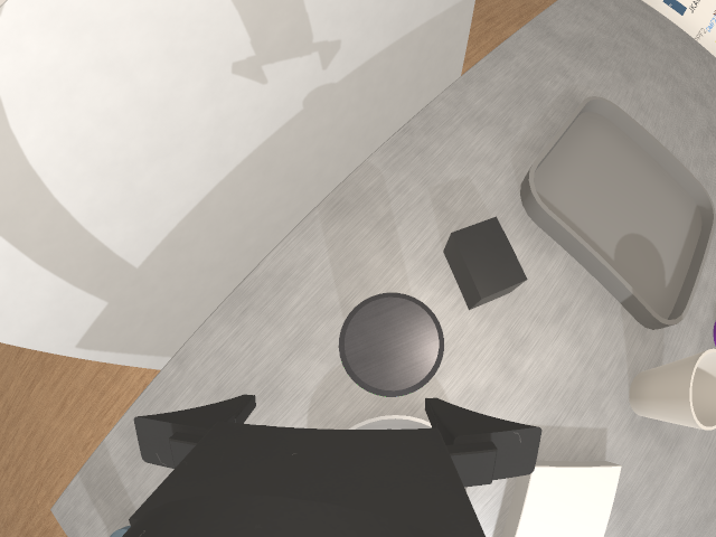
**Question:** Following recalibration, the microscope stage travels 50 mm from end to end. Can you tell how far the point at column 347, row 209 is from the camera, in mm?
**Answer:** Approximately 381 mm.

